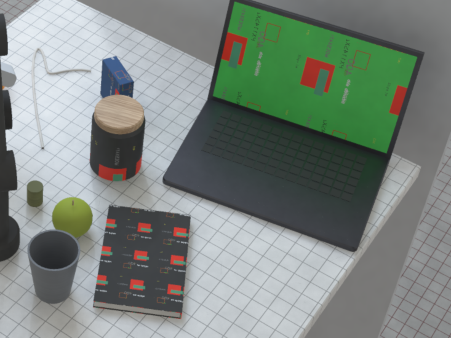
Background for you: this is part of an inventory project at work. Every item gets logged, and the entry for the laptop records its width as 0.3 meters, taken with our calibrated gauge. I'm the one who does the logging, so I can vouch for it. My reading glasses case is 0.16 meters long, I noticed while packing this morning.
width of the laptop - 0.3 meters
